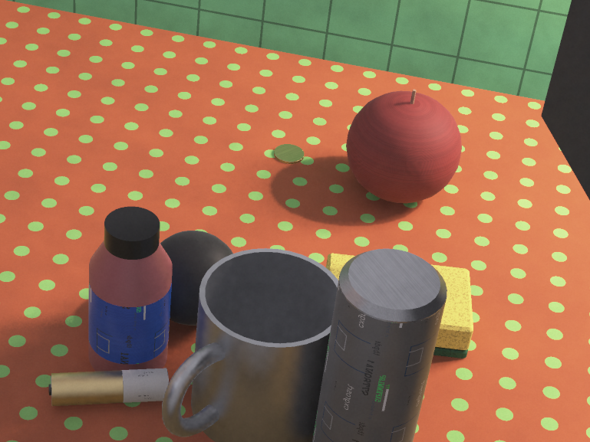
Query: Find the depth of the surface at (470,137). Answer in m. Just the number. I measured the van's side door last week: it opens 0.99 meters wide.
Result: 0.985
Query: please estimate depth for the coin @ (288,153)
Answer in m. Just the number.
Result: 0.942
